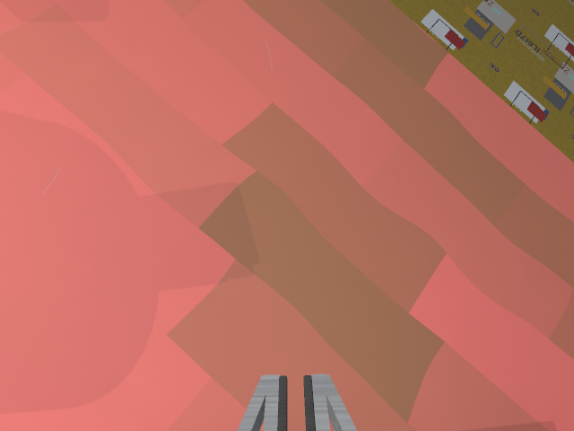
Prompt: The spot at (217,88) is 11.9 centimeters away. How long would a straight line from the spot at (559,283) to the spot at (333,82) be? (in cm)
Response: 12.2 cm.

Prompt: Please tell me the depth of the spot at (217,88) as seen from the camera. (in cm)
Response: 11.9 cm.

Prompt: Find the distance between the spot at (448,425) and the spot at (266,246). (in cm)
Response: 8.5 cm.

